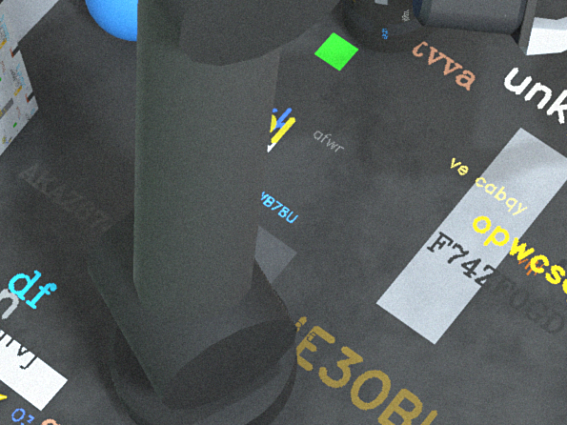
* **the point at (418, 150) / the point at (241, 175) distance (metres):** 0.335
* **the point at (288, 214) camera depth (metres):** 1.268
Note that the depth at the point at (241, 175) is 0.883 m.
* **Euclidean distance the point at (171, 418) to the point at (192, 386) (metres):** 0.063
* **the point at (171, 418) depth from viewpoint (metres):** 1.079
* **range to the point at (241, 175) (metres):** 0.883
